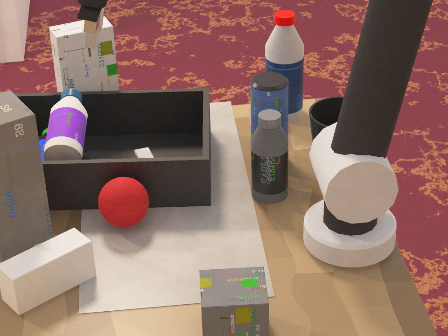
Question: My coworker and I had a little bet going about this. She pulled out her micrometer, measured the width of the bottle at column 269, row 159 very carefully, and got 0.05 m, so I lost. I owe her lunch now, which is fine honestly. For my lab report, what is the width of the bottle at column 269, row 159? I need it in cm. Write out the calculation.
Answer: Actual size ≈ 5.0 cm (your figure)
Answer: 5.0 cm
